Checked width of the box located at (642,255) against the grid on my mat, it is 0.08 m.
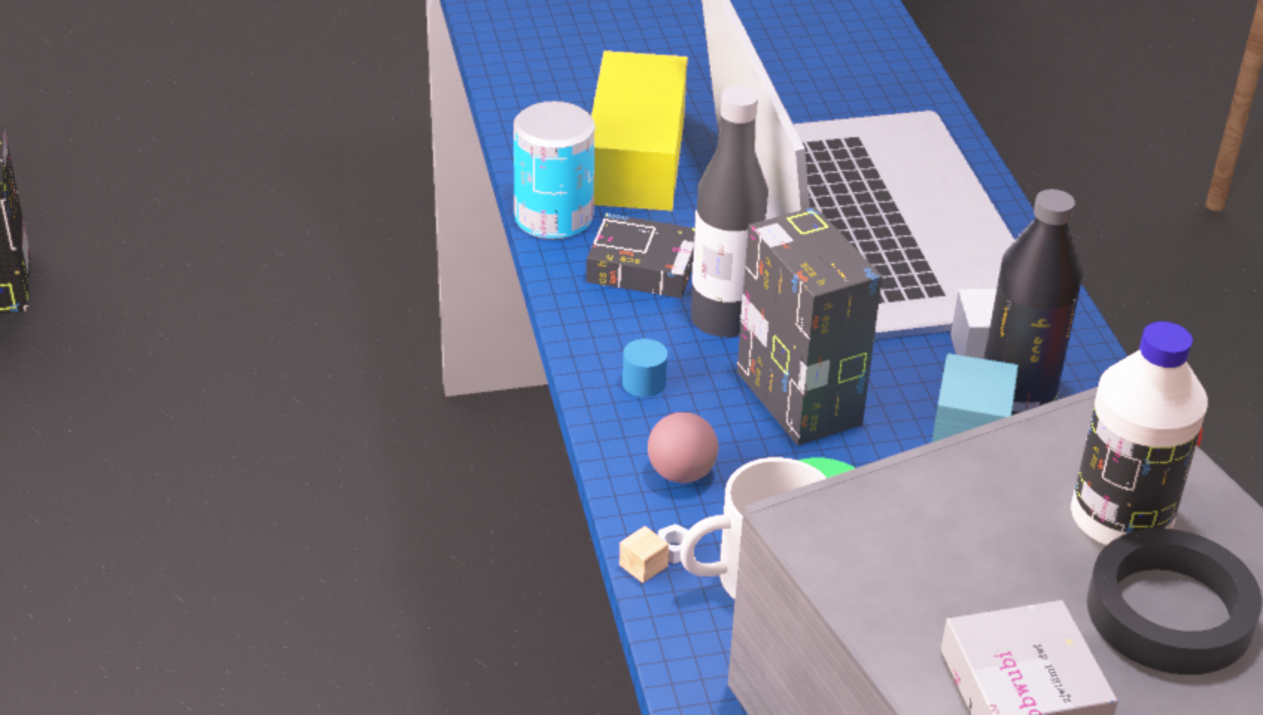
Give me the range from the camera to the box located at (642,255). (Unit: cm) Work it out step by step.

Physical span ≈ 8.0 cm (as stated)
Edges: (592, 247), (693, 264)
Apparent span = √((693 - 592)² + (264 - 247)²) = 102 px
Focal length ≈ 1980 px
Depth = focal length · physical span / apparent span = 1980 · 8.0 / 102 = 155.3 cm
